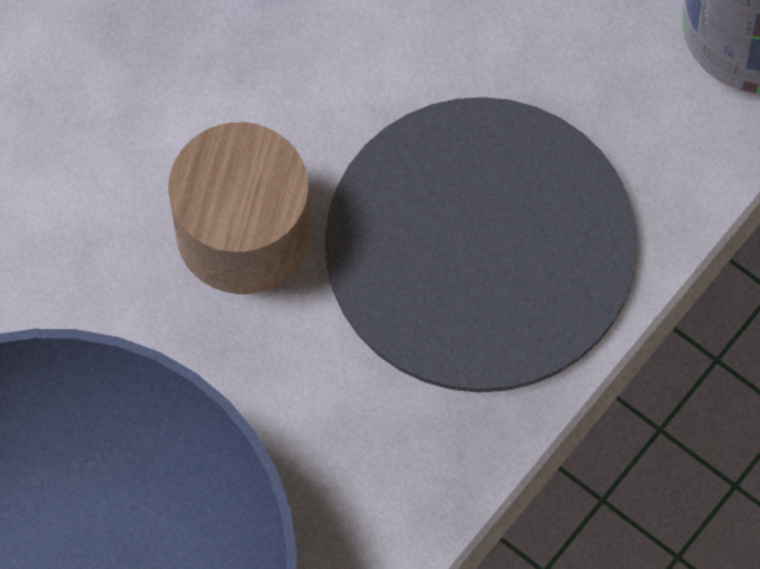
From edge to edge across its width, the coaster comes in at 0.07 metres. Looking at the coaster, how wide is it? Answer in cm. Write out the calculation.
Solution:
True size = 7.0 cm (as stated)
There's nothing to calculate: the width is 7.0 cm.
